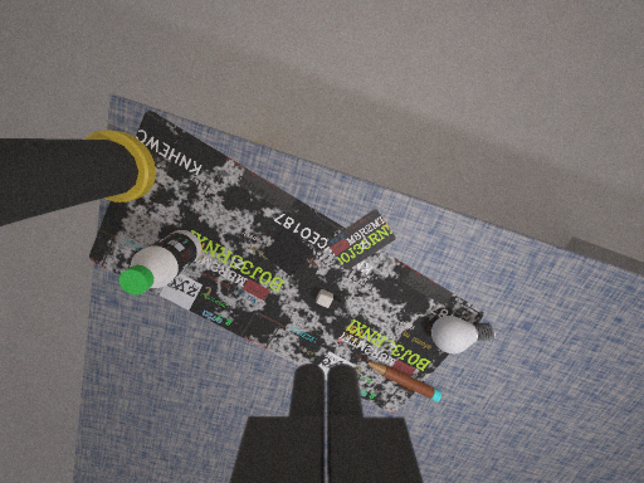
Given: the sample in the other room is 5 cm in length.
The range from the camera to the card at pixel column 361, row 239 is 42.1 cm.
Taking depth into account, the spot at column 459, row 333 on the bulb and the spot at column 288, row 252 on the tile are 26.6 cm apart.
